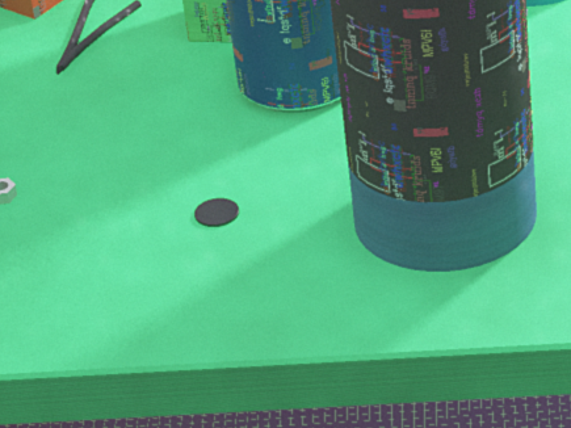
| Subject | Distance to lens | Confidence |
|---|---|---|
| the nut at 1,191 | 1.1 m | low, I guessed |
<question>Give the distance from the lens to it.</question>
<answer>1.212 m</answer>
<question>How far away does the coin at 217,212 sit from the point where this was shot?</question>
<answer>1.186 m</answer>
